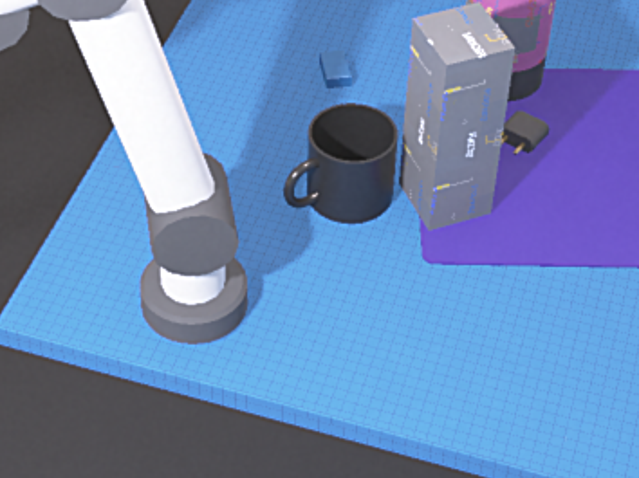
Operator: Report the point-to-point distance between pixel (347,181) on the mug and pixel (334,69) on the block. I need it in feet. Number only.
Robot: 0.7
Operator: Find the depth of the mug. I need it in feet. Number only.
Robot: 4.7
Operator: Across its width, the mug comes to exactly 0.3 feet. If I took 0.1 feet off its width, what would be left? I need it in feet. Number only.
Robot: 0.2
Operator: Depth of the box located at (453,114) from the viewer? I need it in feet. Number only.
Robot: 4.6
